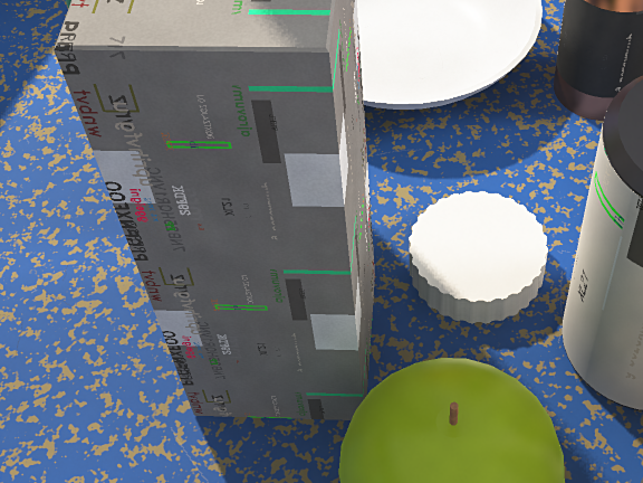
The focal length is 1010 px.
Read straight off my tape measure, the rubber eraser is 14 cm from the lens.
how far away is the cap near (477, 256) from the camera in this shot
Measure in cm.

40.7 cm.

